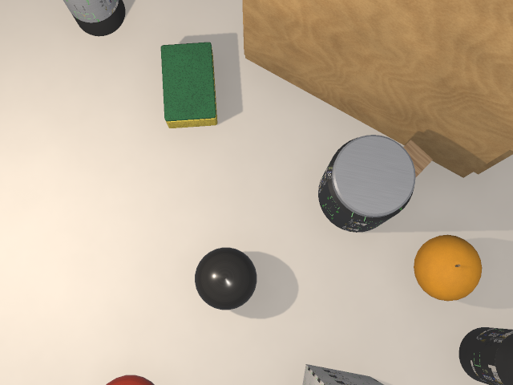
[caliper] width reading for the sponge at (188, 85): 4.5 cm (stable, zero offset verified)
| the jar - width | 6.7 cm |
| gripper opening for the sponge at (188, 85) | 4.5 cm |
